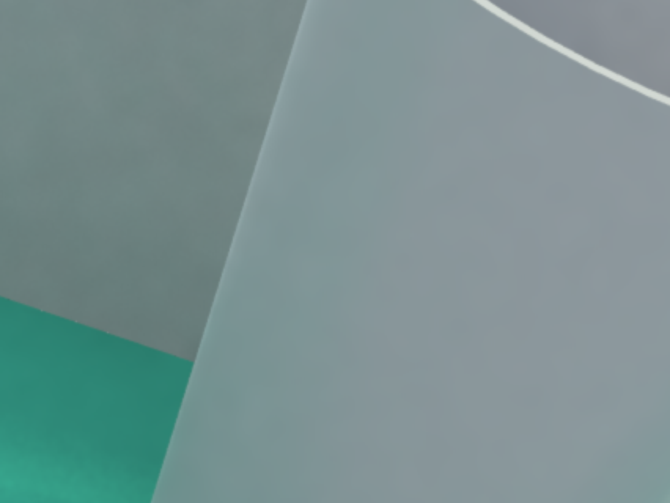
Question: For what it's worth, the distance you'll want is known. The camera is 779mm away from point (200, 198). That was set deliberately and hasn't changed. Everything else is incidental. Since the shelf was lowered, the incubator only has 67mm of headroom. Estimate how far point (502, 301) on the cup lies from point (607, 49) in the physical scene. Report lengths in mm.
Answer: 89mm

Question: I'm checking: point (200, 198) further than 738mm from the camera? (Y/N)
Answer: Y

